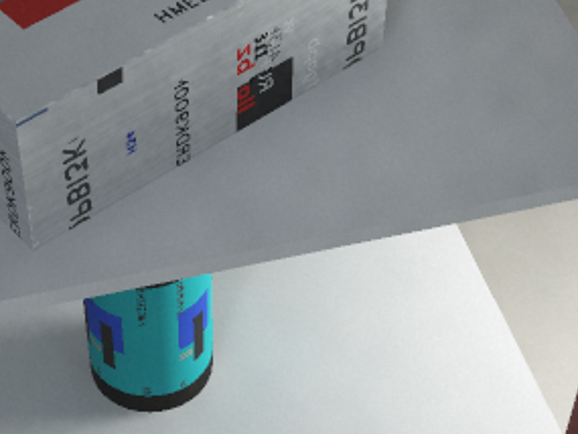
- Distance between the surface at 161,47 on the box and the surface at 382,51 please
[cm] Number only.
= 14.5
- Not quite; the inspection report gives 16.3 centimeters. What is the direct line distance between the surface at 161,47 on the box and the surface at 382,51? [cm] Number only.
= 16.3
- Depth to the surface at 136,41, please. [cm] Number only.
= 69.2
